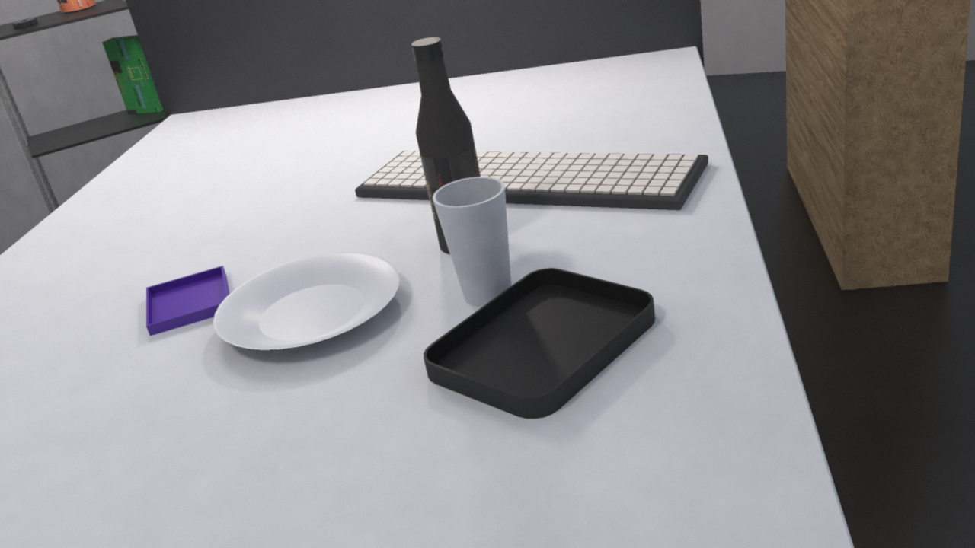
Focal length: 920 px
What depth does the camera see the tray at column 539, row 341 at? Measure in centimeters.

83.4 cm

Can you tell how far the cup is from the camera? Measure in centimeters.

86.6 cm

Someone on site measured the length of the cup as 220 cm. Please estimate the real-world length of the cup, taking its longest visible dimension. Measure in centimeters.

It looks closer to 11.9 cm, so I'd double-check that 220 cm.

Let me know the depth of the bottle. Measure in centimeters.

95.4 cm

